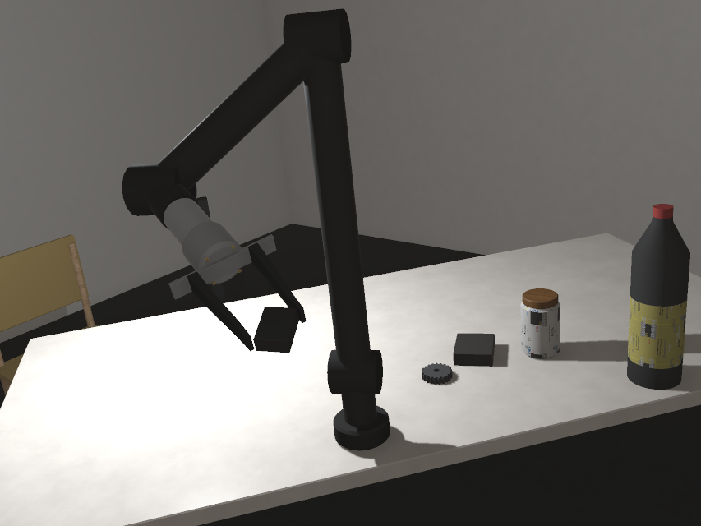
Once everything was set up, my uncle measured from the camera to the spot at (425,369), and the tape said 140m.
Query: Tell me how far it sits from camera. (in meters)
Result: About 1.321m, going by the photo. Is 140m a typo?
